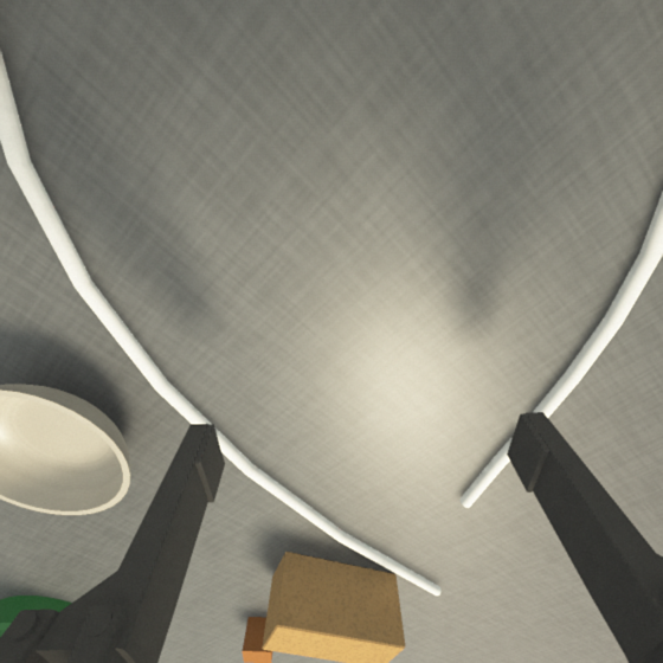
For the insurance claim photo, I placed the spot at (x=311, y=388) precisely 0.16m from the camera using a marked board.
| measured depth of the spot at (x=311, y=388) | 0.16m |
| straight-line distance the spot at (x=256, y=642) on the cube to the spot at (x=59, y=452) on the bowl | 0.205m |
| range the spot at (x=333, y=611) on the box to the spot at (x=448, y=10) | 0.277m |
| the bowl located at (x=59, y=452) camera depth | 0.178m |
